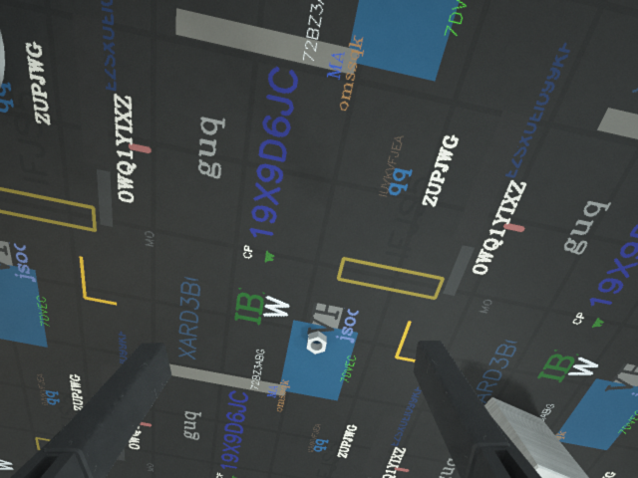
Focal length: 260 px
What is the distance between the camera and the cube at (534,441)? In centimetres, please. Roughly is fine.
17

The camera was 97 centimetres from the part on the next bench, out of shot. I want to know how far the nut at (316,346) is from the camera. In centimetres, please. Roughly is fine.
19

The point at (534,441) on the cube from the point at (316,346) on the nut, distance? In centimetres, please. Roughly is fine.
16

